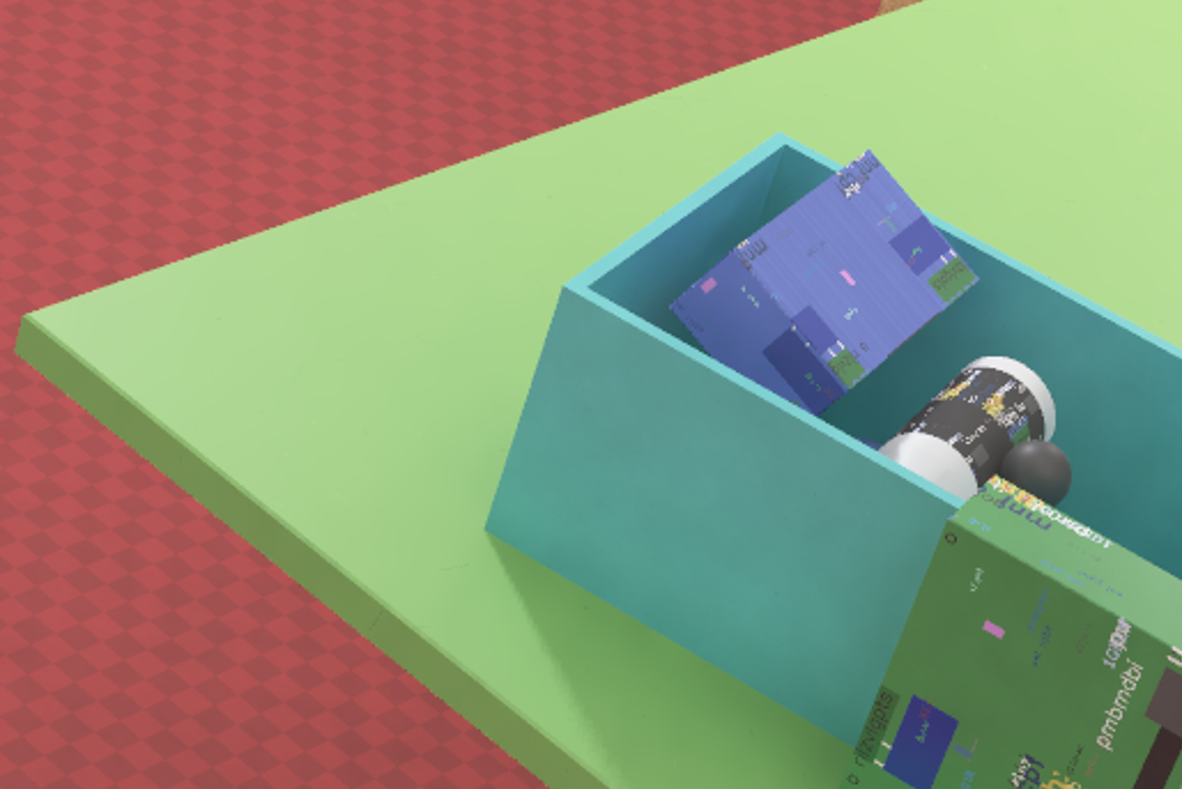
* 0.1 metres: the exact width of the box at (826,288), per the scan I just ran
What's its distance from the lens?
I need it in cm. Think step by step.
Real size ≈ 10.0 cm (given)
Edge pixels: (766, 224), (882, 361)
Size in pixels = √((882 - 766)² + (361 - 224)²) = 180 px
Focal length ≈ 3820 px
Depth = focal length × real size / size in pixels = 3820 × 10.0 / 180 = 212.2 cm
